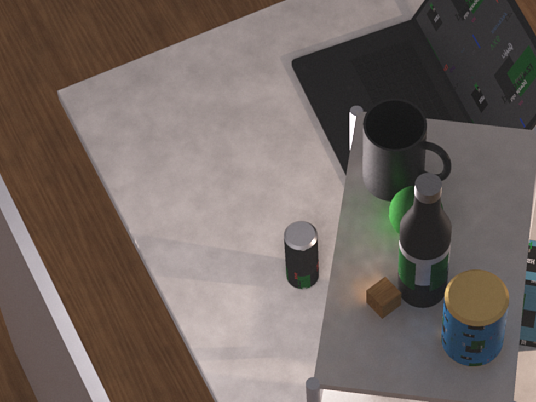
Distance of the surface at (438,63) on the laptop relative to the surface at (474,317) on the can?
Roughly 1.18m
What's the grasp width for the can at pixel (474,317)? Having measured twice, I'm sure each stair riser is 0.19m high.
Roughly 0.07m
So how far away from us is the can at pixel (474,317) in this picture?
Roughly 2.11m
